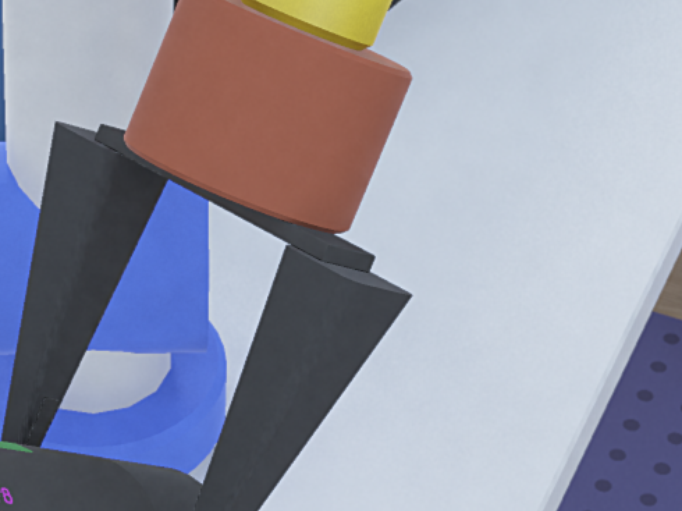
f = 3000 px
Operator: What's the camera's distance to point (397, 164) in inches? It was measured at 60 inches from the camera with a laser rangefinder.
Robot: 60 inches
